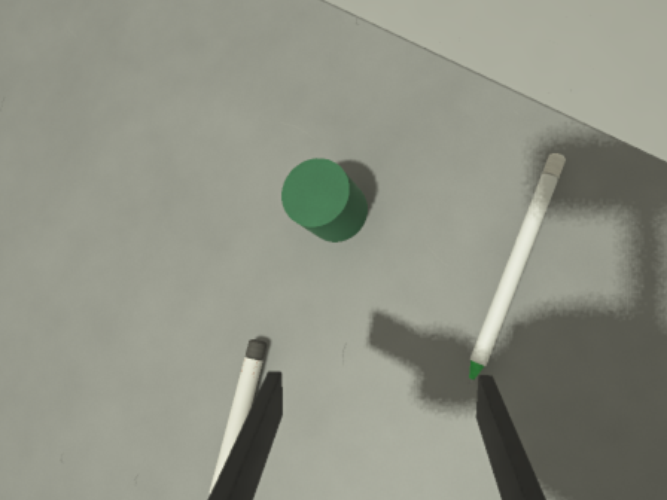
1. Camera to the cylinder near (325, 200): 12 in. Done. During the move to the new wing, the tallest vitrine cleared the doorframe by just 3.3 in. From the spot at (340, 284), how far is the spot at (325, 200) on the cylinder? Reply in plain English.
Straight line: 2.4 in.
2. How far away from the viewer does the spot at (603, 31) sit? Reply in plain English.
48.8 in from the camera.
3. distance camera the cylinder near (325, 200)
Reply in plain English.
That's 12 in.
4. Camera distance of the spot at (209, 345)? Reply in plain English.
14.1 in.
